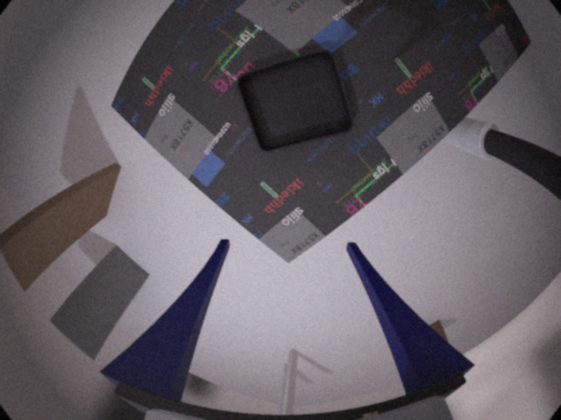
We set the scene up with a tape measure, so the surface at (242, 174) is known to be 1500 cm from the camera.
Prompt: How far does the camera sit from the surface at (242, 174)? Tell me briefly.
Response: It looks closer to 42.7 cm, so I'd double-check that 1500 cm.

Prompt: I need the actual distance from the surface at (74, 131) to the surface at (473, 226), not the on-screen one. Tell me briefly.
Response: Around 304.1 cm.

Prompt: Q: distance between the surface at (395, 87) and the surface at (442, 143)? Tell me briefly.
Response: Straight line: 85 cm.

